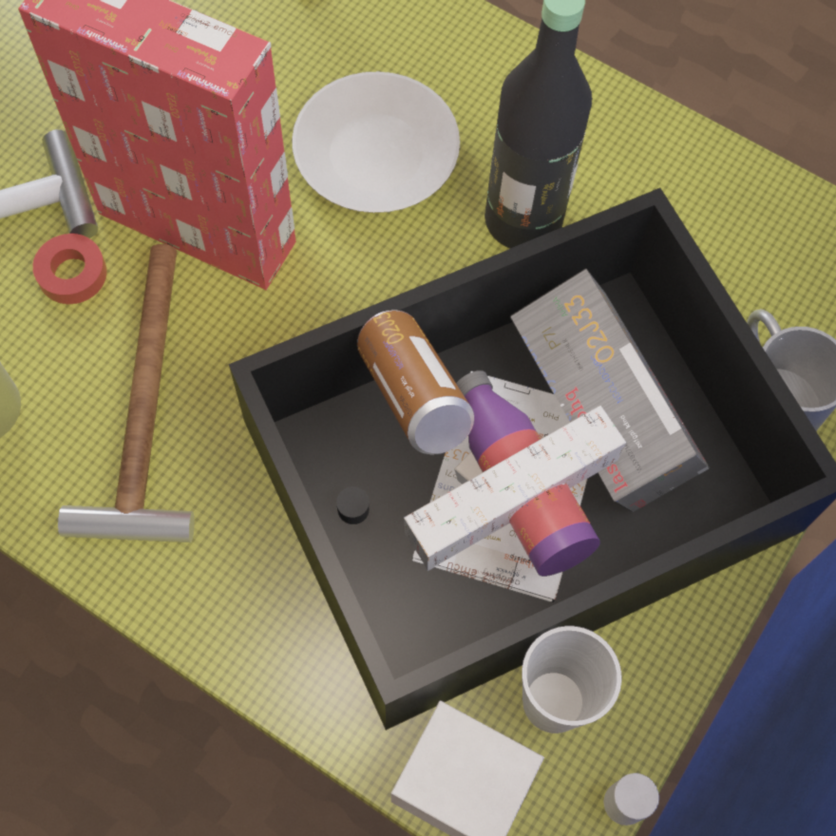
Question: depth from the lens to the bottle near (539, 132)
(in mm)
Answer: around 1025 millimeters

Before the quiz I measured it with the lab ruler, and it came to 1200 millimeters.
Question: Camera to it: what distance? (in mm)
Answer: 1200 millimeters

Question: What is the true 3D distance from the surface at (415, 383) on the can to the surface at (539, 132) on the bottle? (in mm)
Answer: around 282 millimeters

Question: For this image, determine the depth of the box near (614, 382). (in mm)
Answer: around 1227 millimeters

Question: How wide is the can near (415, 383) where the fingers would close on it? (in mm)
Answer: around 59 millimeters

